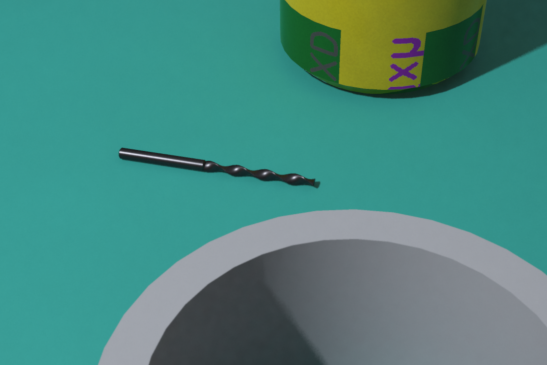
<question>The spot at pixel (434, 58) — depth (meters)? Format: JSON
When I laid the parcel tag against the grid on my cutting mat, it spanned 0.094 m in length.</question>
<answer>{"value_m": 0.281}</answer>
